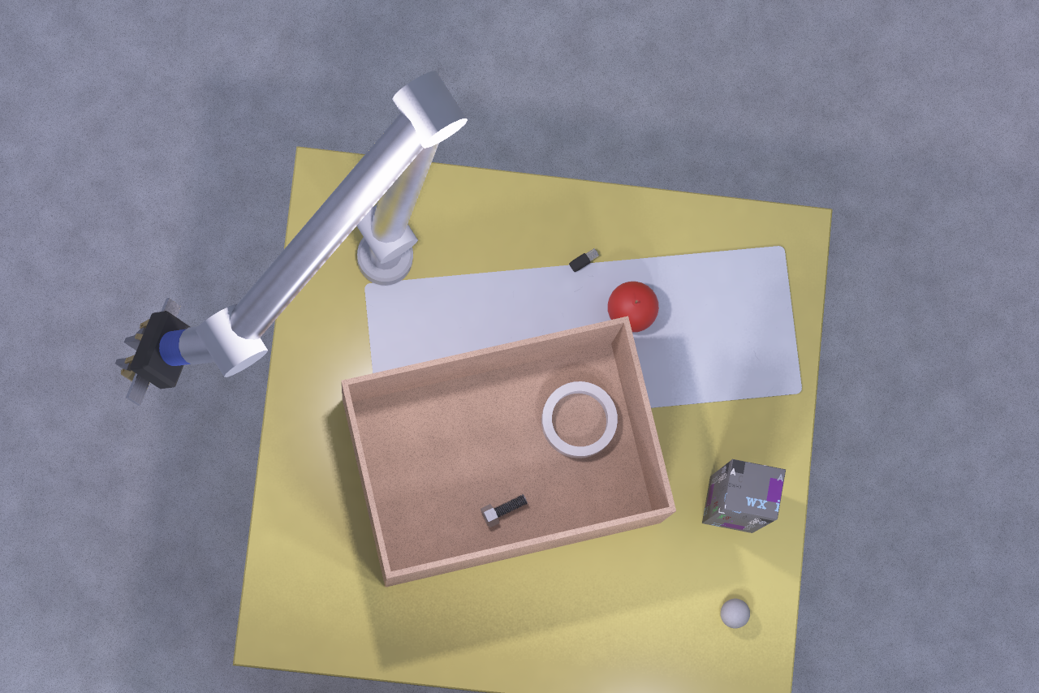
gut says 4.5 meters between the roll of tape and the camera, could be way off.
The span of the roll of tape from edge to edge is 0.1 meters.
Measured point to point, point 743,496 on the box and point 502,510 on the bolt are 0.35 meters apart.
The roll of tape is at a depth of 3.3 meters.
